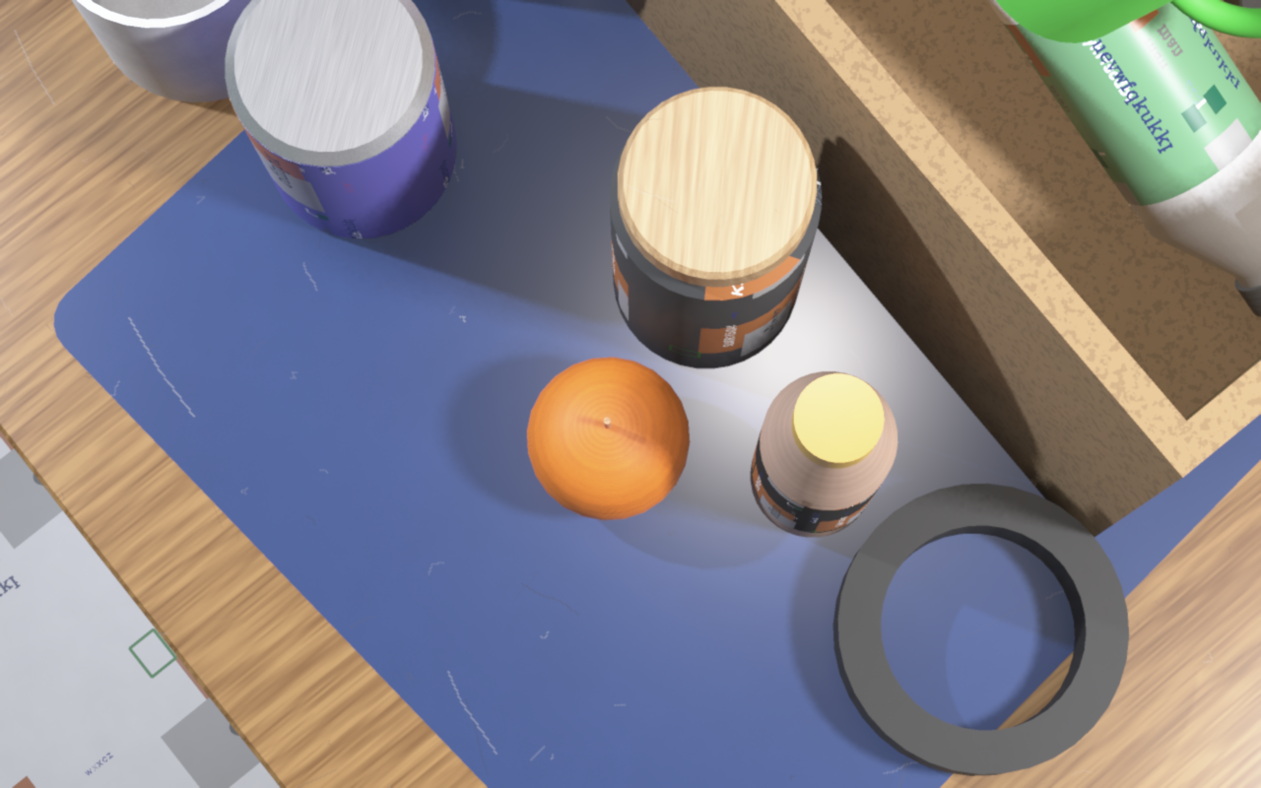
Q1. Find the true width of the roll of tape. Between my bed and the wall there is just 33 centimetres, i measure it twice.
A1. 10.7 centimetres

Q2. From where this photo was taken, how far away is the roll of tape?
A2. 88.8 centimetres

